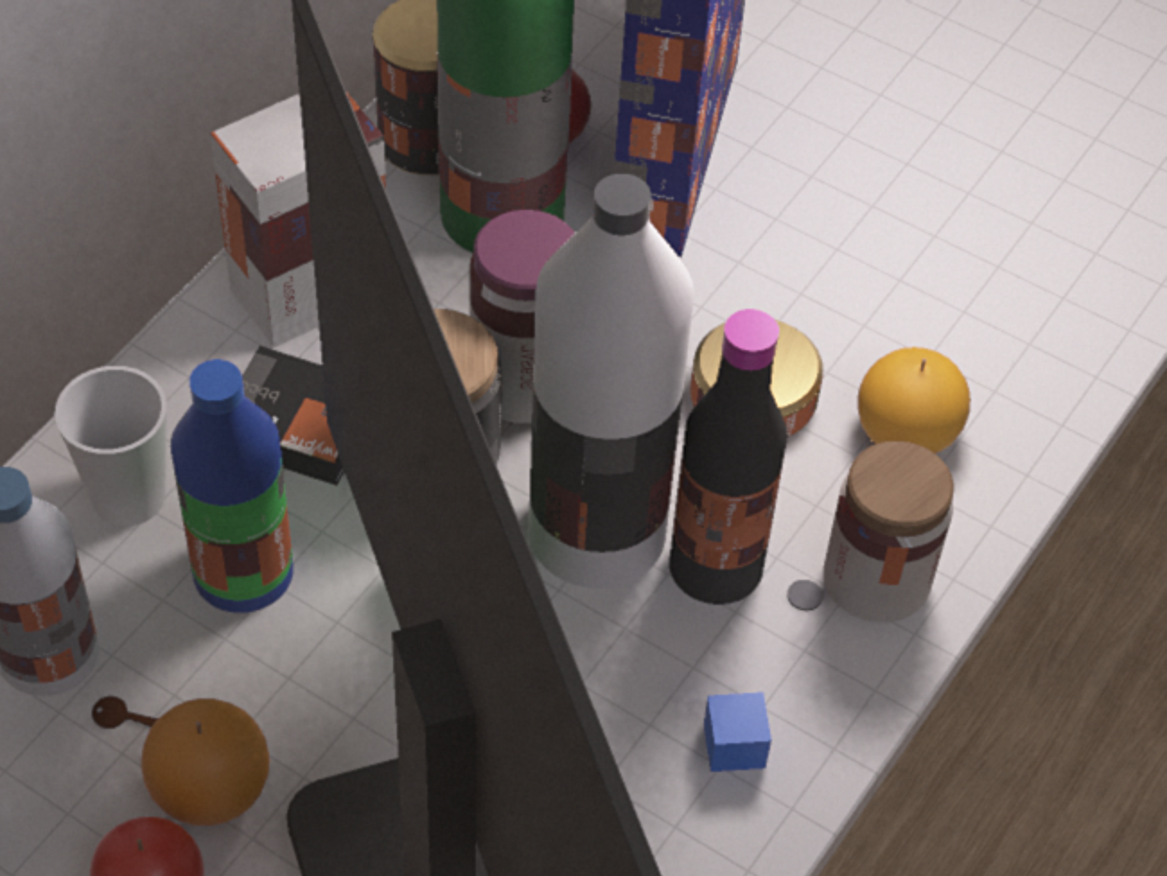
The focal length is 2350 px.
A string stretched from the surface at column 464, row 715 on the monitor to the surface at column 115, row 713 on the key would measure 0.386 m.
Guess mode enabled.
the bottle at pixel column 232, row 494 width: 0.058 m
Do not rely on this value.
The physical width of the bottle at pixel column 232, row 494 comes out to 0.061 m.
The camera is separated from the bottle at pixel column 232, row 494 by 1.361 m.
